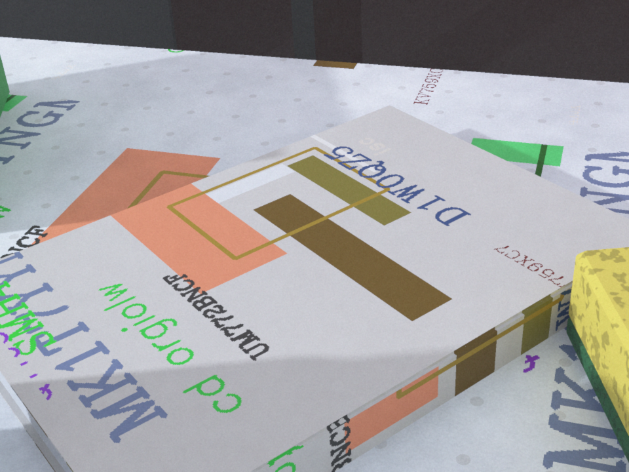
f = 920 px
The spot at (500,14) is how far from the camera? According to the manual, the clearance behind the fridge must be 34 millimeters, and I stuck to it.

2265 millimeters or so.

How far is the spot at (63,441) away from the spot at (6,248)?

The distance is about 126 millimeters.

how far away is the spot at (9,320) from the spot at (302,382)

~94 millimeters

